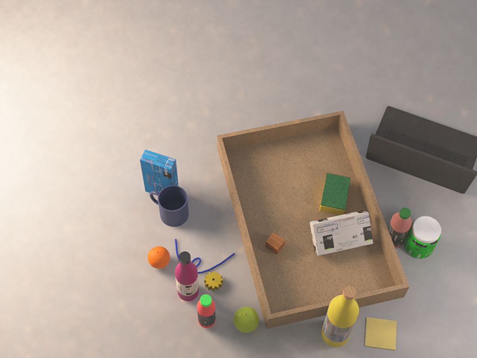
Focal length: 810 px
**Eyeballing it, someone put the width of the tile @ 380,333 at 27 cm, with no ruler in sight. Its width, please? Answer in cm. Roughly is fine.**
8

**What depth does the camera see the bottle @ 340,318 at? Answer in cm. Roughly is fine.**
202

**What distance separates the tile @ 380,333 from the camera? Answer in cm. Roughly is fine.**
220

